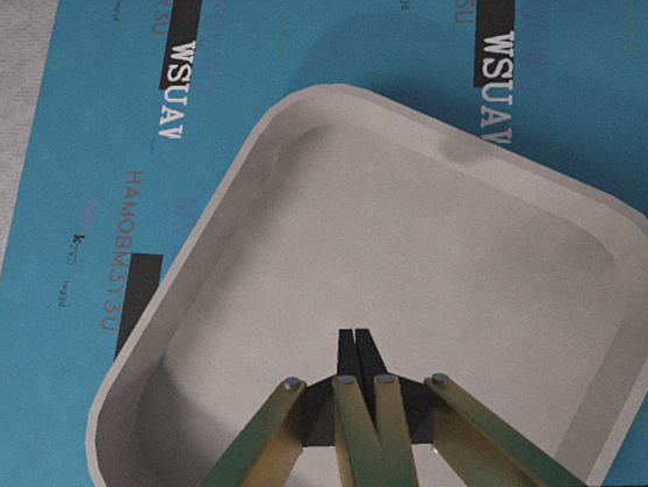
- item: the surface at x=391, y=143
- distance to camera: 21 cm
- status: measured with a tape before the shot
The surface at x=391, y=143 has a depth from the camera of 21 cm.
